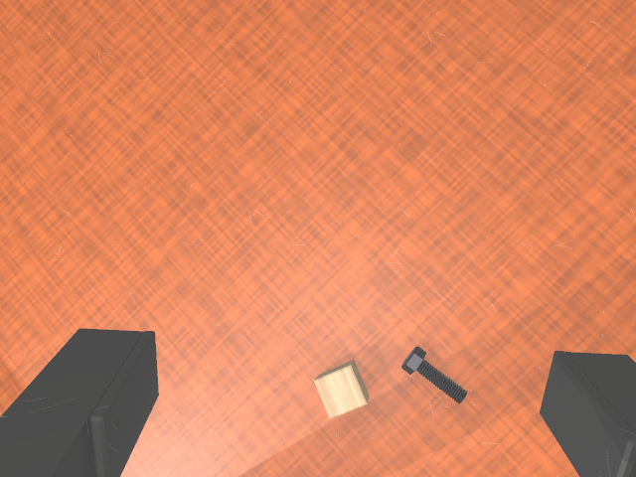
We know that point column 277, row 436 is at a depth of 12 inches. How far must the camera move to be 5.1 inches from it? 6.9 inches.
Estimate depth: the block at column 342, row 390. 11 inches.
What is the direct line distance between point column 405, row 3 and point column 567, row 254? 7.3 inches.
